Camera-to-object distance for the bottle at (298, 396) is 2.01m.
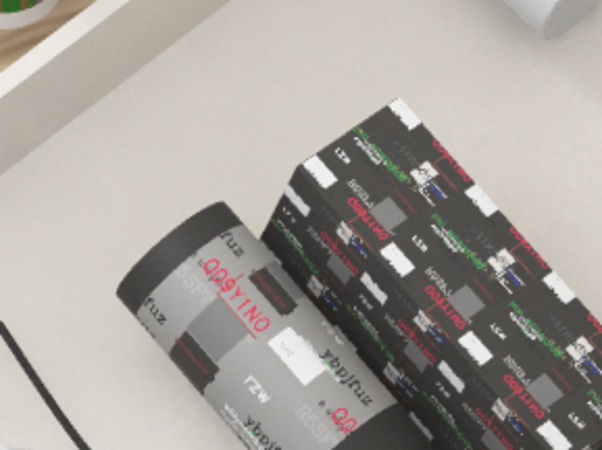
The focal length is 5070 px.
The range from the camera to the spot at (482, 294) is 2.02m.
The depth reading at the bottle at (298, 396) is 2.01m.
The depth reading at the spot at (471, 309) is 2.01m.
